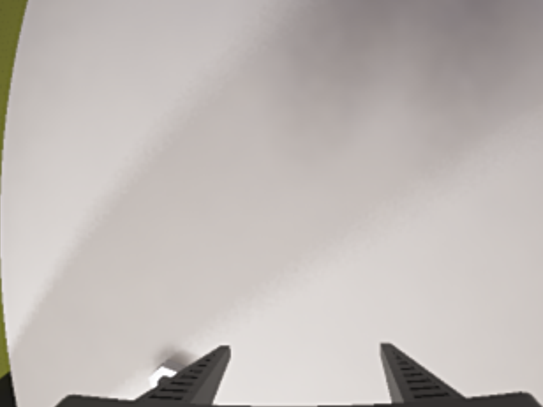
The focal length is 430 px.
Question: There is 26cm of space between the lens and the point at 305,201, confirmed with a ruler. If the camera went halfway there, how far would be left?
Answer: 13cm

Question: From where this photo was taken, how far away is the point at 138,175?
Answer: 27.2cm

